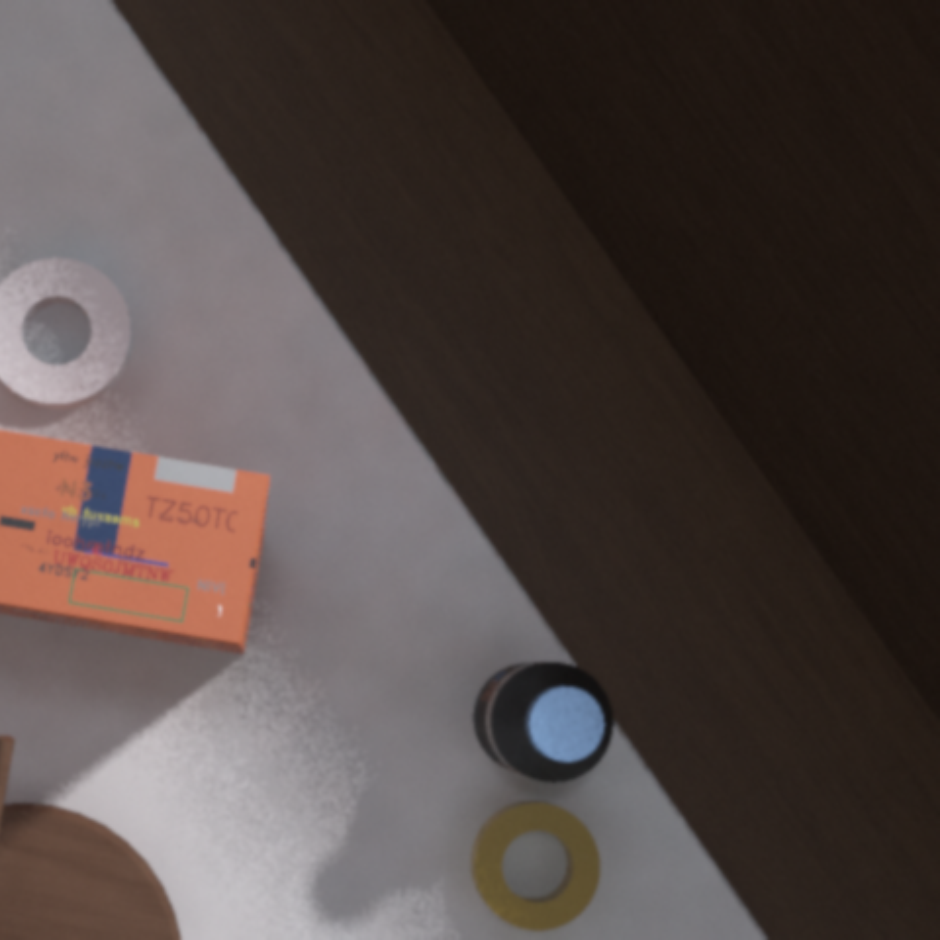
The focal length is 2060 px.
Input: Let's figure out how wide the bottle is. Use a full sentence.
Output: Measured across, the bottle comes to 49 millimetres.
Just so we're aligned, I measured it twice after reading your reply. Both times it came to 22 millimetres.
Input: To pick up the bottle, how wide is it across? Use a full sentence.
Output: Edge to edge, the bottle spans 22 millimetres.
